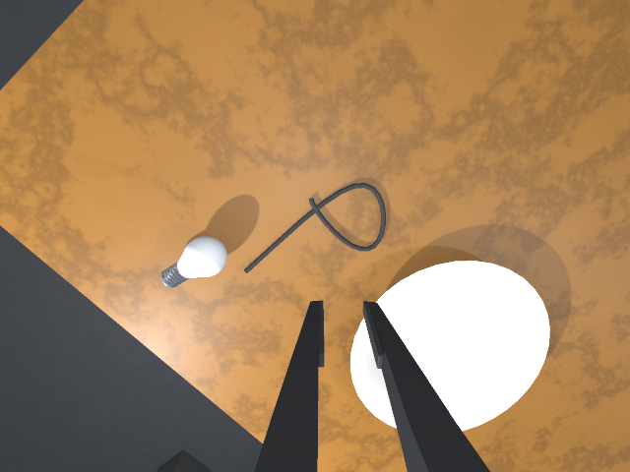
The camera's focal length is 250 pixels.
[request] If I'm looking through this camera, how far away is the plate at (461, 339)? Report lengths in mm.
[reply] 253 mm
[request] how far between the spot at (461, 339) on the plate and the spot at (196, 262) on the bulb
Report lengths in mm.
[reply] 257 mm
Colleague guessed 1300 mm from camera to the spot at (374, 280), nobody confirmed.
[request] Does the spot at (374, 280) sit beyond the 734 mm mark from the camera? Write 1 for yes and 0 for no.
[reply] 0
